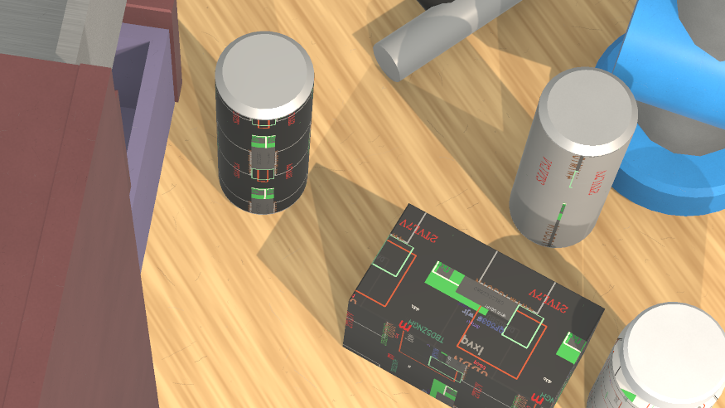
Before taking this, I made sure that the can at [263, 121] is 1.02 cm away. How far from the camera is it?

1.02 cm can't be right. It looks like about 1.02 m.

